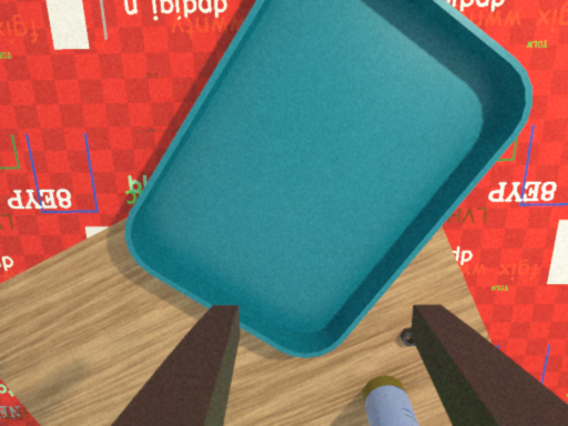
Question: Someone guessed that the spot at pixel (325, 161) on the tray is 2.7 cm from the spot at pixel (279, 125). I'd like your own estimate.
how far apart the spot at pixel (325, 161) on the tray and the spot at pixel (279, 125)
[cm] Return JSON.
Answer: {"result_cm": 5.1}

